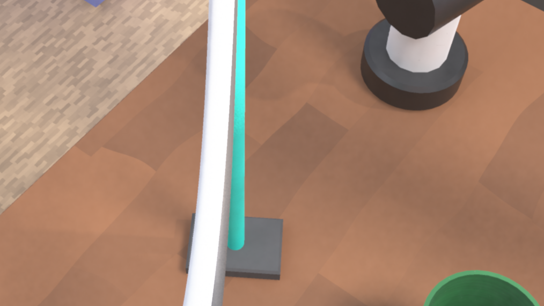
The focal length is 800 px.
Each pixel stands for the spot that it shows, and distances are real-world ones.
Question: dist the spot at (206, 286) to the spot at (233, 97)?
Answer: 105 millimeters

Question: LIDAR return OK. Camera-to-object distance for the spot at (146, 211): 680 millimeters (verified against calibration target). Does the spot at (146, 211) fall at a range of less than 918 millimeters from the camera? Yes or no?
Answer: Yes

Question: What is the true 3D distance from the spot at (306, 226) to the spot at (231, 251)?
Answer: 72 millimeters

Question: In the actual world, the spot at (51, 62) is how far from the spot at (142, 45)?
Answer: 190 millimeters

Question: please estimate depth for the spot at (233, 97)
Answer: 390 millimeters

